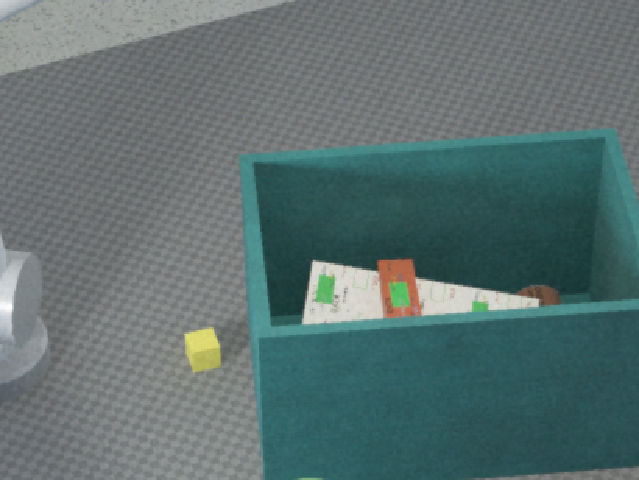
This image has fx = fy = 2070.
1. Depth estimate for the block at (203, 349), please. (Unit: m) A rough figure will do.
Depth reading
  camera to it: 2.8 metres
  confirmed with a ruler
2.8 metres
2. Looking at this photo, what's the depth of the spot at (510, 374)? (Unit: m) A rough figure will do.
Around 2.5 metres
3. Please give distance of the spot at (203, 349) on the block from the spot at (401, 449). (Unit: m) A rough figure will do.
Around 0.3 metres
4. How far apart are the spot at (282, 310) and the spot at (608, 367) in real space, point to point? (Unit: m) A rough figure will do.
Around 0.5 metres
